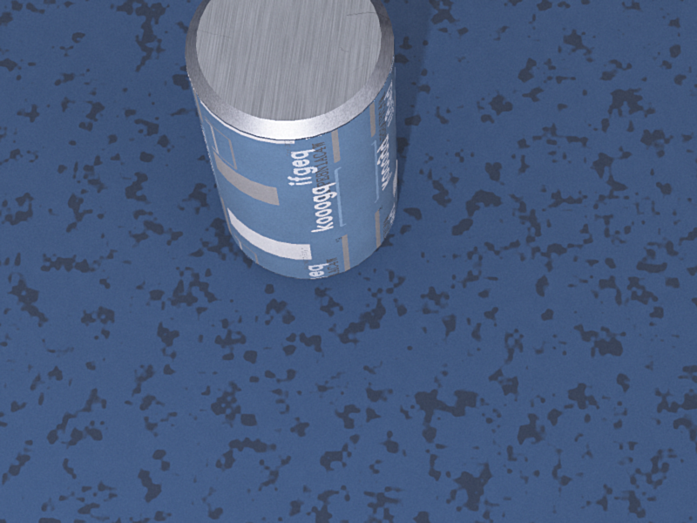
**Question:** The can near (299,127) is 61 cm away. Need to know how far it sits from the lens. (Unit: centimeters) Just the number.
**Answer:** 61

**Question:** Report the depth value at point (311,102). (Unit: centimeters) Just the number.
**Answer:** 61.2

